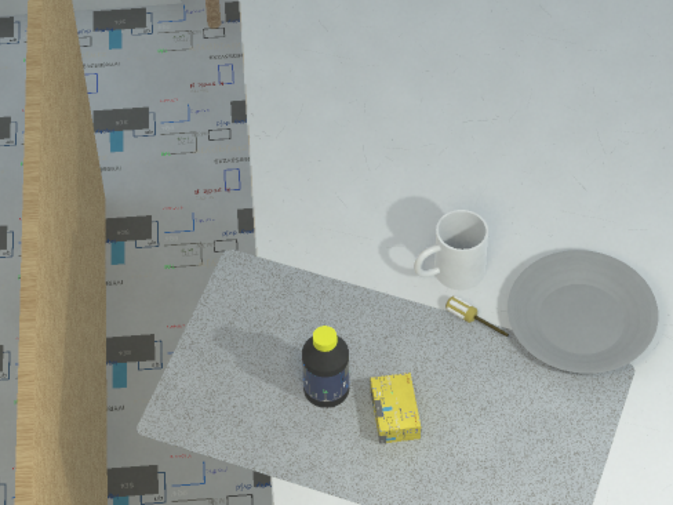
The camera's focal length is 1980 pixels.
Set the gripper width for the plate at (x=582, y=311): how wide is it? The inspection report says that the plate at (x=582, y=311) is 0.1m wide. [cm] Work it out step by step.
True size ≈ 10.0 cm (your figure)
Answer: 10.0 cm
